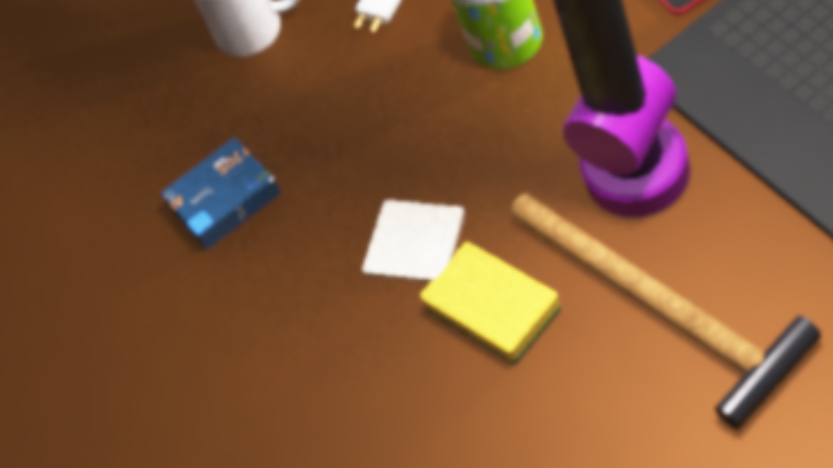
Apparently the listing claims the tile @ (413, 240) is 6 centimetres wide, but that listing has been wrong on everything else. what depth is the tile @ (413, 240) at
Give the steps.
True size ≈ 7.9 cm
Edge pixels: (374, 237), (455, 246)
Size in the image = √((455 − 374)² + (246 − 237)²) = 81 px
Focal length ≈ 2170 px
Distance = focal length × true size / size in the image = 2170 × 7.9 / 81 = 211.6 cm
